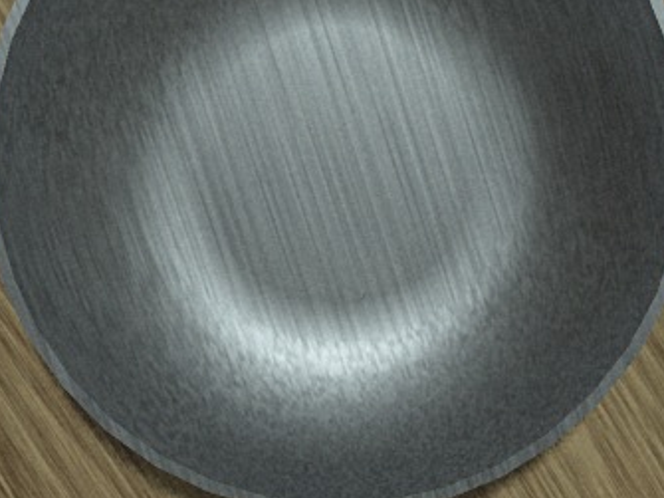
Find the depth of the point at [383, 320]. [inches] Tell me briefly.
About 12 inches.
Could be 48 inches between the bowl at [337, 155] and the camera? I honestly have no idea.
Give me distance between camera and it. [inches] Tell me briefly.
I'd say 12 inches.
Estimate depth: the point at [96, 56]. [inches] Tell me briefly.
That's 11 inches.
